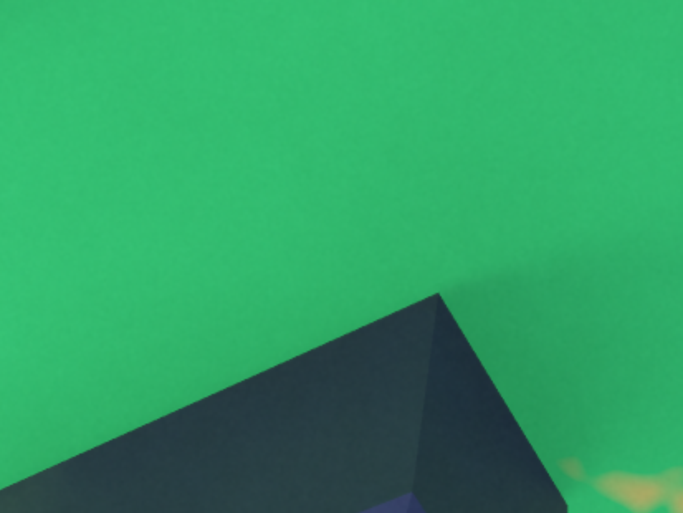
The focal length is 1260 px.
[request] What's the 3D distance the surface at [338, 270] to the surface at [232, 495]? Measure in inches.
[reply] 1.2
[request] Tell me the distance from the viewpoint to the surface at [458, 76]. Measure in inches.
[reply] 5.4
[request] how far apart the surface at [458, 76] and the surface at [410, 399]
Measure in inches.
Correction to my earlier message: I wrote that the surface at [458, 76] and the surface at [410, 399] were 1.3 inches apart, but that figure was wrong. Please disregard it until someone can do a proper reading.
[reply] 1.4
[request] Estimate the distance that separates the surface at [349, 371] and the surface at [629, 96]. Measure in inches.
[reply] 1.7
